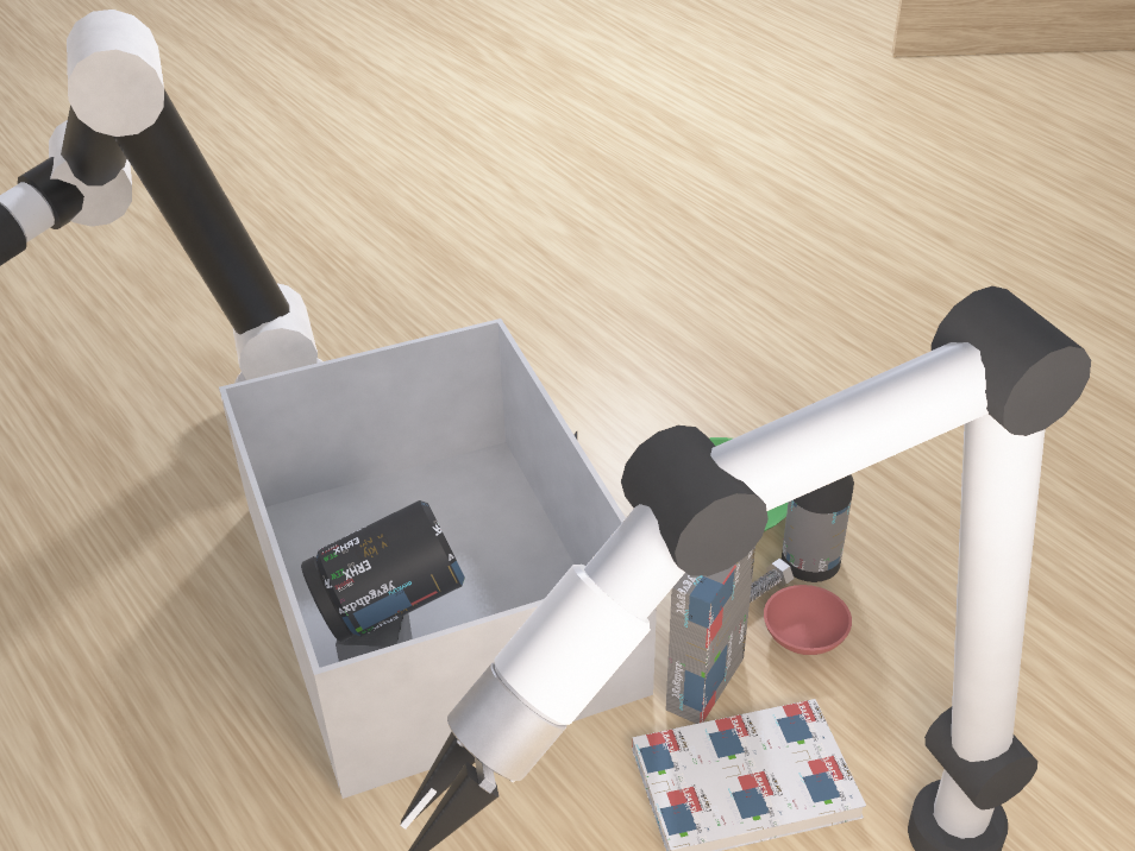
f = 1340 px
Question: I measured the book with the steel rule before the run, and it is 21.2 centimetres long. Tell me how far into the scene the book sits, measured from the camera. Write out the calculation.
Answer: Real size = 21.2 cm (given)
Edges: (649, 800), (842, 756)
Size in pixels = √((842 - 649)² + (800 - 756)²) = 198 px
Depth = focal length · real size / size in pixels = 1340 · 21.2 / 198 = 143.5 cm
